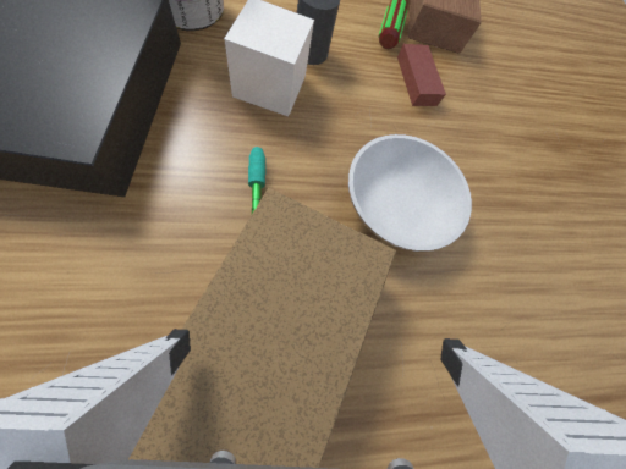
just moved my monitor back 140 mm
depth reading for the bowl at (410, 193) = 224 mm
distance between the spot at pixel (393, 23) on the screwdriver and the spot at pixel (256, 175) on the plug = 210 mm
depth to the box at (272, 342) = 135 mm
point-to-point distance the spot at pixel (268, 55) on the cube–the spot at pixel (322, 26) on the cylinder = 72 mm
